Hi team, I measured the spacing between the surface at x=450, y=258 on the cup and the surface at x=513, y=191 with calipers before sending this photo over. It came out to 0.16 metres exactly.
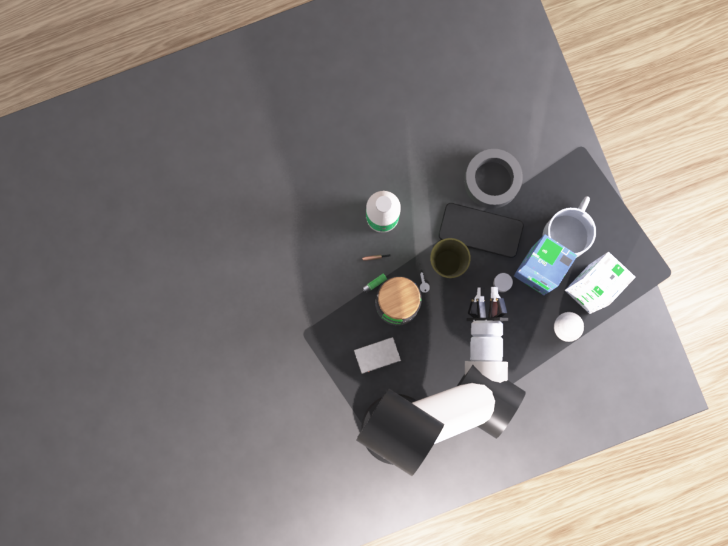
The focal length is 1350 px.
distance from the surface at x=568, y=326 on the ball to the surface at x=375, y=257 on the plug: 0.36 metres
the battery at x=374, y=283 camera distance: 2.35 metres
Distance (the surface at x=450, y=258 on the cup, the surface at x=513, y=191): 0.16 metres
